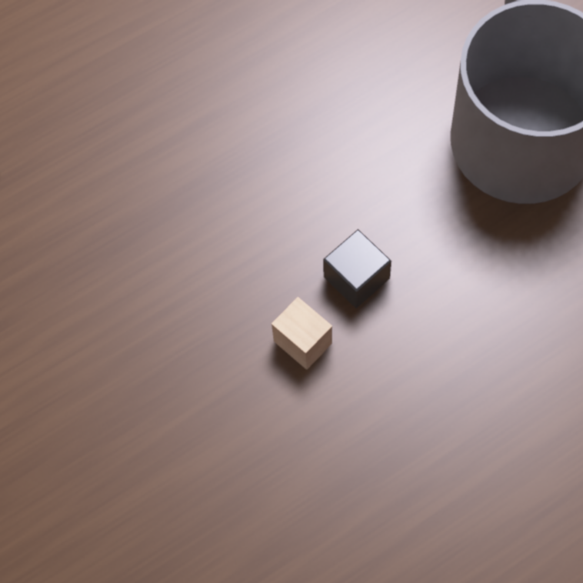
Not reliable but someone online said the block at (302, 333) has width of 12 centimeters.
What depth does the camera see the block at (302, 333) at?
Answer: Its depth is about 80 centimeters.
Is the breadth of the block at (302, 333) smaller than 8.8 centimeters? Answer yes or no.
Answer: Yes
